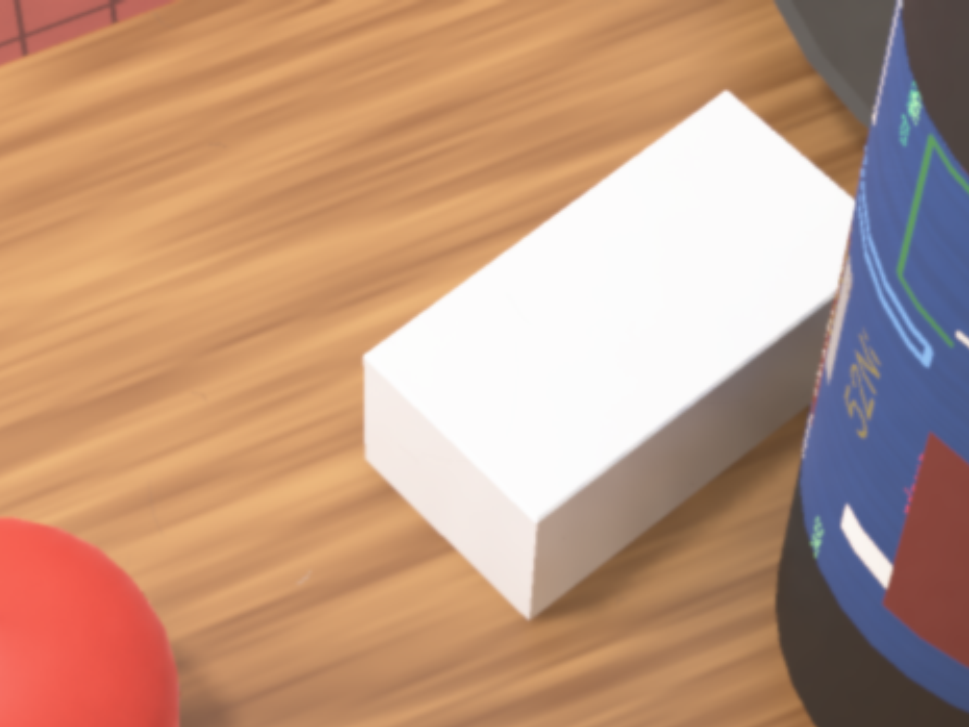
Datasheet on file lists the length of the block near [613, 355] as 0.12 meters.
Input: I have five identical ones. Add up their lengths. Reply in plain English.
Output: Going by the figure you gave, it's 0.6 meters.
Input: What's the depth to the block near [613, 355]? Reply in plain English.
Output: The block near [613, 355] is at a depth of 0.735 meters.
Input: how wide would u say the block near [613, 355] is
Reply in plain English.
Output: Width-wise, the block near [613, 355] comes in at 0.071 meters.
